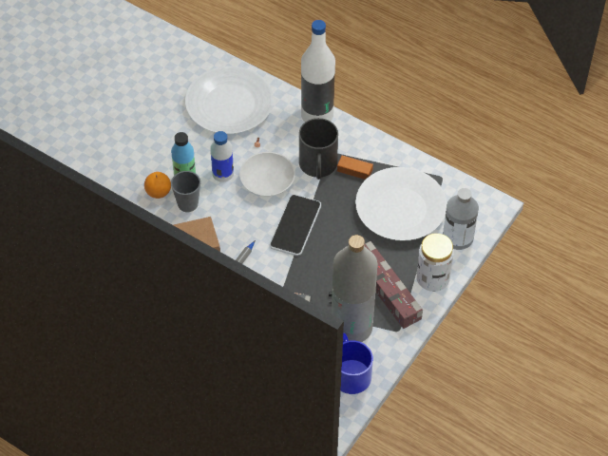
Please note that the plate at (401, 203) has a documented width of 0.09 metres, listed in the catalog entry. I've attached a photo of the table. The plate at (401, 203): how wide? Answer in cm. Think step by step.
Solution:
Physical size = 9.0 cm (as stated)
No estimate is needed, so the answer is 9.0 cm.
